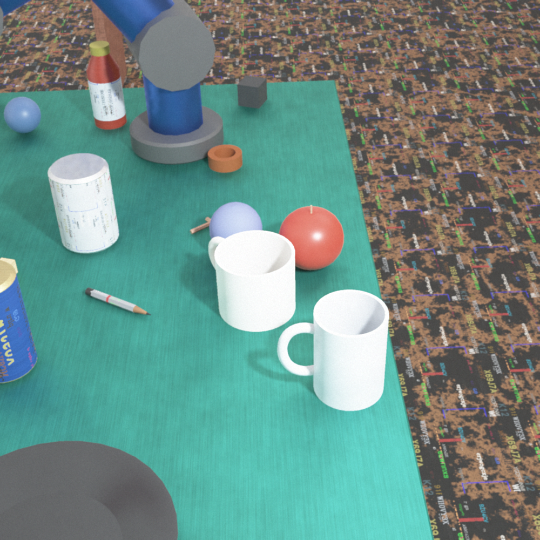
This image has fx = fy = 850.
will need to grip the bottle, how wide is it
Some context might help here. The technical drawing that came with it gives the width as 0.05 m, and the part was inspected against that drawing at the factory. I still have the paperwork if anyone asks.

0.05 m.

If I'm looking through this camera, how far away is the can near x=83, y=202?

Approximately 1.037 m.

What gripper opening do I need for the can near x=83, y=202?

Approximately 0.072 m.

